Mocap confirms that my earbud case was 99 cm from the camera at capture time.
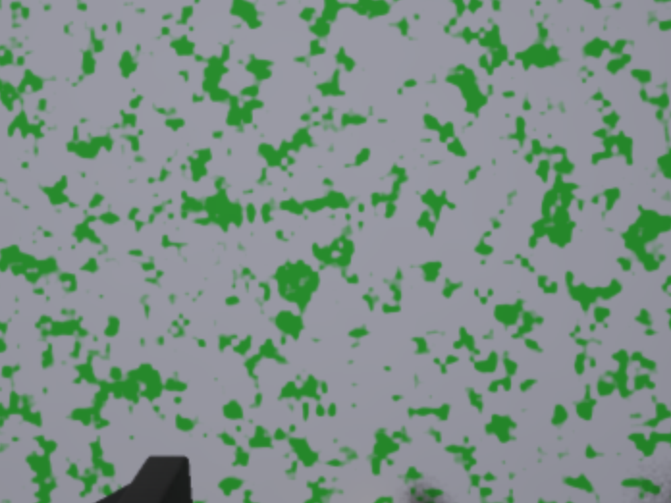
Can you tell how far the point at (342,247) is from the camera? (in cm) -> 20.1 cm
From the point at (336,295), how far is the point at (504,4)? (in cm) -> 10.7 cm
